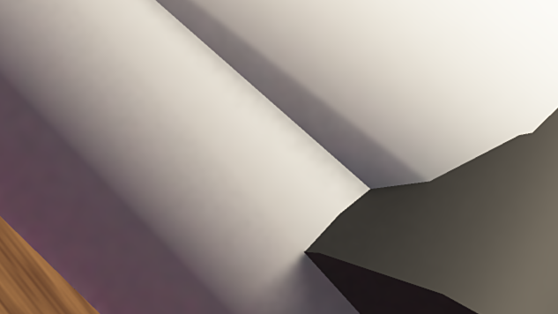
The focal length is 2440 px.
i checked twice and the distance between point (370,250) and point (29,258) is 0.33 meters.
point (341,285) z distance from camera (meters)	0.385
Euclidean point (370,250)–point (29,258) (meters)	0.33
